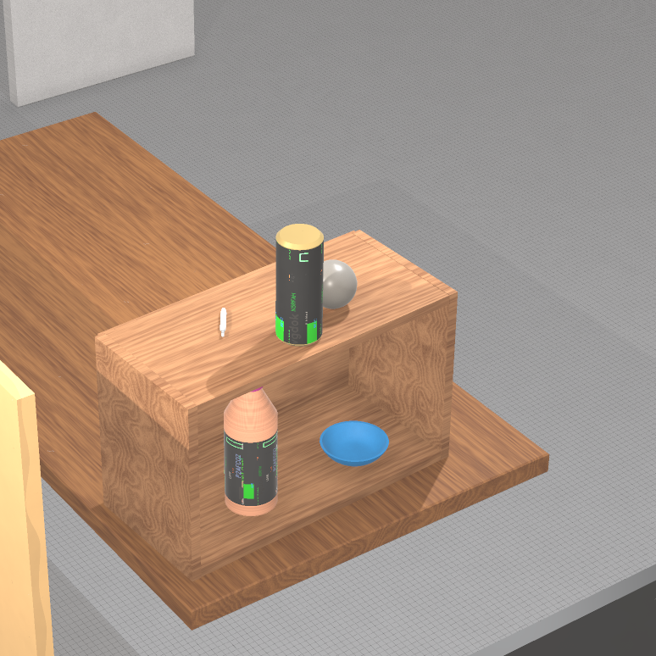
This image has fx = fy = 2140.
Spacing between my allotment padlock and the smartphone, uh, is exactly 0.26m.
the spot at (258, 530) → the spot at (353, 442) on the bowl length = 0.2m
